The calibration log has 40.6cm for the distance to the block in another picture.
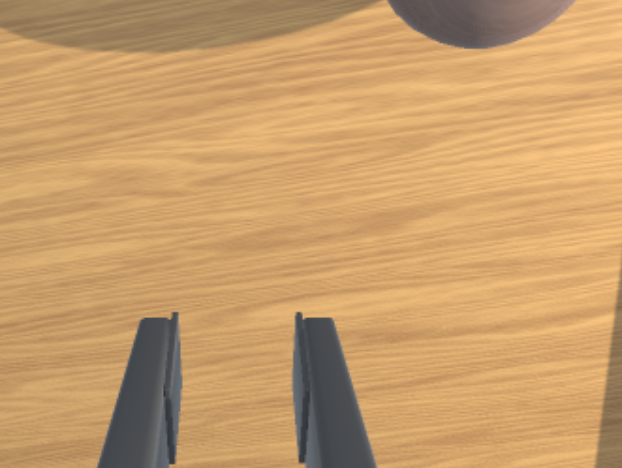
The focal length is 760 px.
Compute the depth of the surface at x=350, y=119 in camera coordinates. roughly 29.5cm
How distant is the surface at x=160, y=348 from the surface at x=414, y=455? roughly 32.6cm
